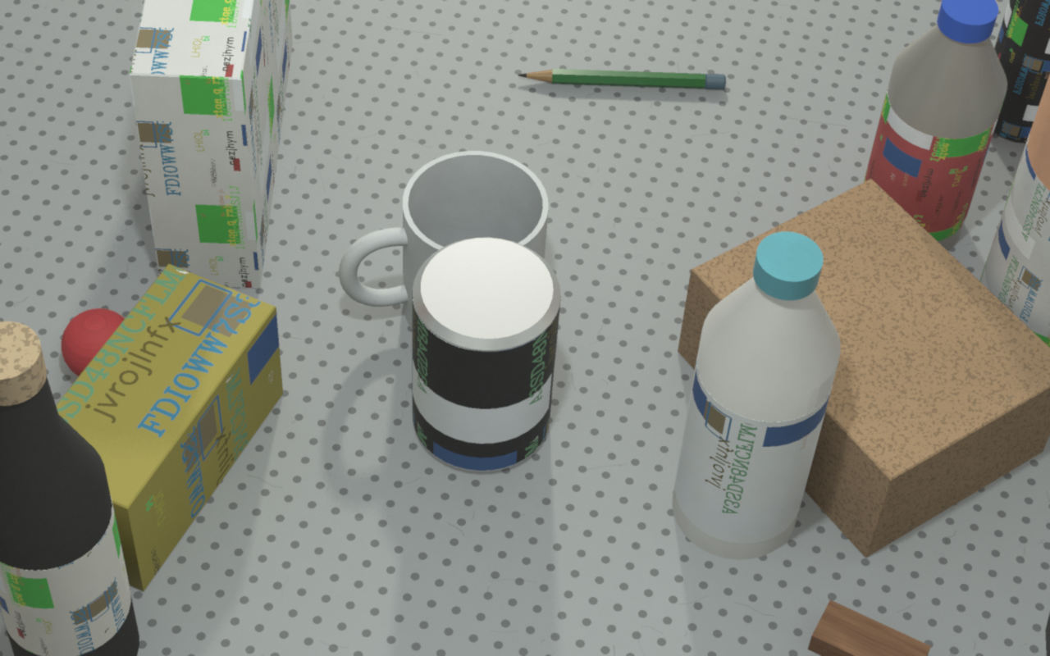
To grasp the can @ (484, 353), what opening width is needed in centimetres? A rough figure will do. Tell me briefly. 7 centimetres wide.
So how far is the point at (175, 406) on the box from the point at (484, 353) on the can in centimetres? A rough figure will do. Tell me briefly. I get 15 centimetres.
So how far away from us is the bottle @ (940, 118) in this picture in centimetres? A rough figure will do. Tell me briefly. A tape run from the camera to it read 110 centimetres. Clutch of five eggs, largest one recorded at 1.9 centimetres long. The stated value is 110 centimetres.
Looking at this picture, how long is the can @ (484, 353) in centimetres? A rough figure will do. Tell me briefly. 13 centimetres end to end.
